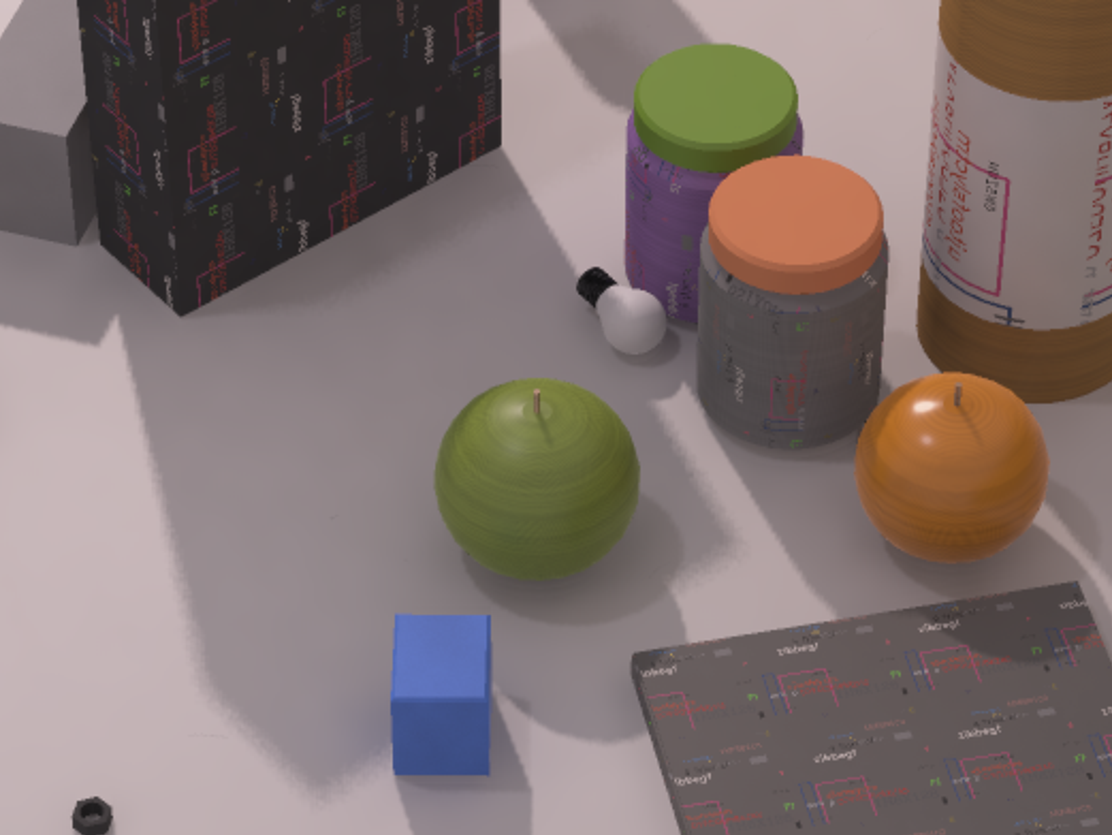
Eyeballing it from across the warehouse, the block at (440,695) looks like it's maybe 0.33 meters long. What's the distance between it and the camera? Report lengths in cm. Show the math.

Actual size ≈ 5.7 cm
Edge pixels: (441, 616), (441, 774)
Size in pixels = 774 - 616 = 158 px
Focal length ≈ 4650 px
Depth = focal length * actual size / size in pixels = 4650 * 5.7 / 158 = 167.8 cm
